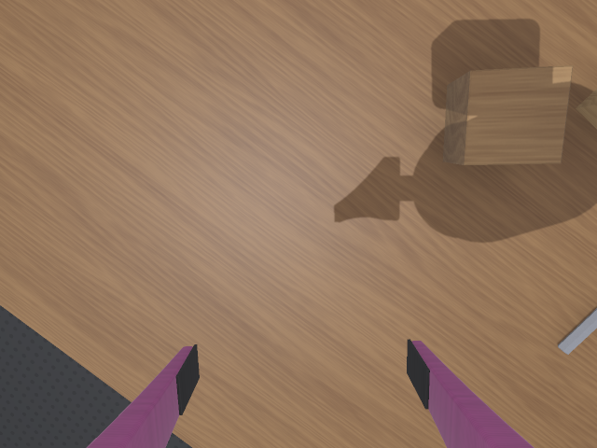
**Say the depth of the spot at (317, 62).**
Roughly 23.8 cm.

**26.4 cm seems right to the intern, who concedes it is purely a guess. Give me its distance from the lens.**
The camera is 23.8 cm from the spot at (317, 62).

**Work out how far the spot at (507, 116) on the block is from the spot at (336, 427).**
Close to 25.5 cm.

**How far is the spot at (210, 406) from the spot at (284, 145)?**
I get 22.4 cm.

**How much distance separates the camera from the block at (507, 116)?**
The block at (507, 116) sits about 18.6 cm away.

